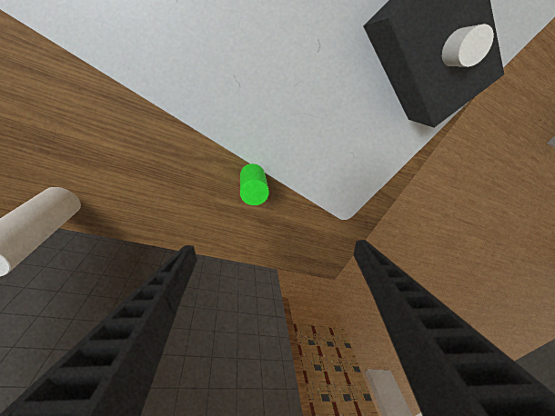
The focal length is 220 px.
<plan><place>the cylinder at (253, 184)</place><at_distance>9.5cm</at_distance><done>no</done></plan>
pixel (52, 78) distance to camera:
16.1cm.
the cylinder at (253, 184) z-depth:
18.6cm.
